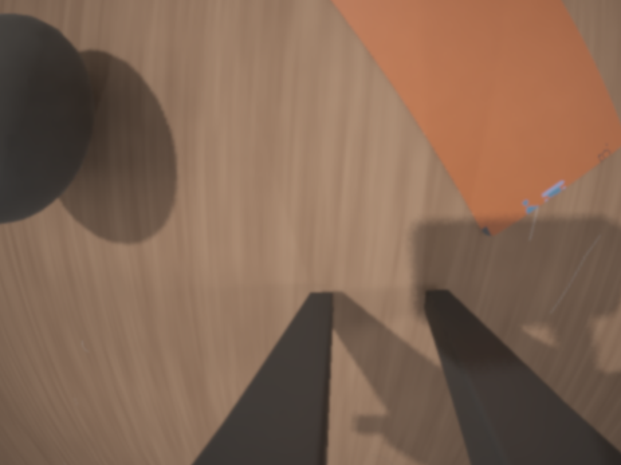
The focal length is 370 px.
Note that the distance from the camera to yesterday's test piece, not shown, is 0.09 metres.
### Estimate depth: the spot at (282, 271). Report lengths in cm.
10.6 cm

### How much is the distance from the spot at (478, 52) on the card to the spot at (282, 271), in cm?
8 cm

